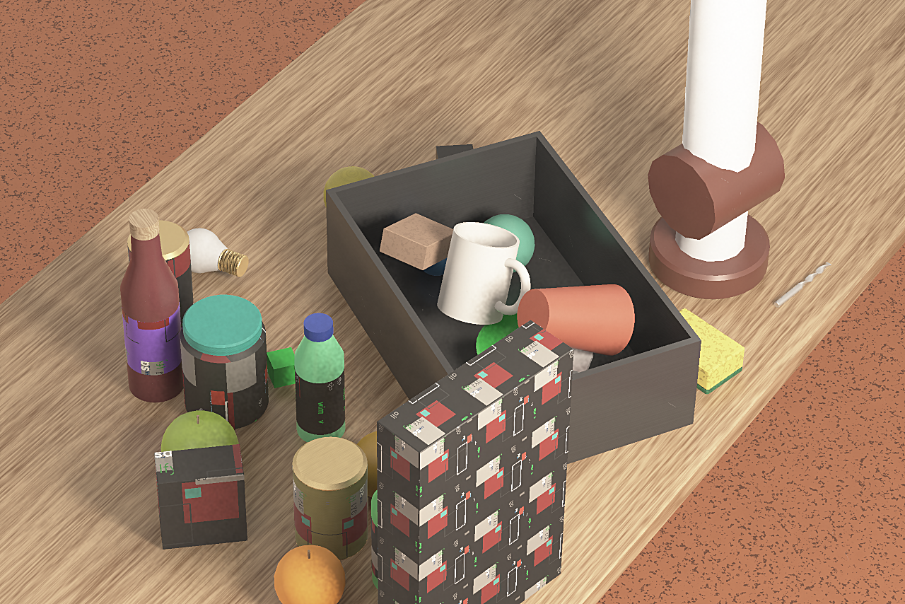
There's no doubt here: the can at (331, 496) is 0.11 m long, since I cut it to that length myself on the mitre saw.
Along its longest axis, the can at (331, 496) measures 0.11 m.
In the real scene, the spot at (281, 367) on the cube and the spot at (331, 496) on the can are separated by 0.26 m, point to point.
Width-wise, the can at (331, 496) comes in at 0.07 m.
